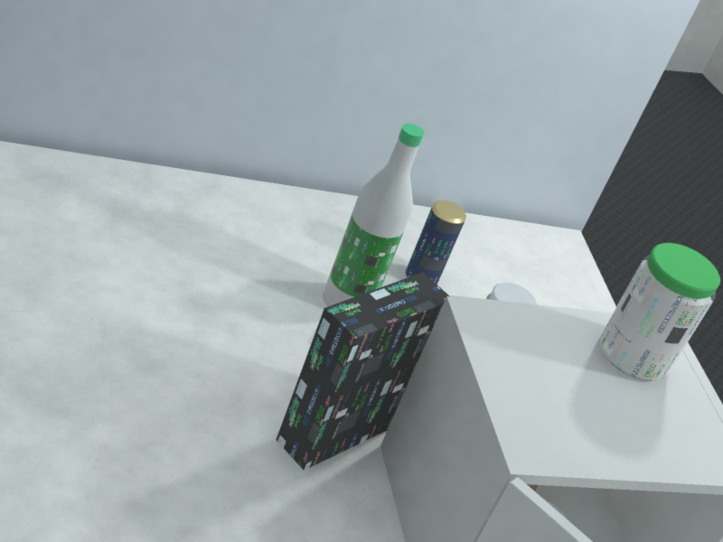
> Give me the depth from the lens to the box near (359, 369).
1.38 m
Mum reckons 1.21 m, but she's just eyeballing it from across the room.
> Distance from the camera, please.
1.38 m
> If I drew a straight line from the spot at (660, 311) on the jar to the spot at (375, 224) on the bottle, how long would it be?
0.44 m
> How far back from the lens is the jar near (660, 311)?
1.3 m
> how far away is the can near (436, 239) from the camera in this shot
1.75 m
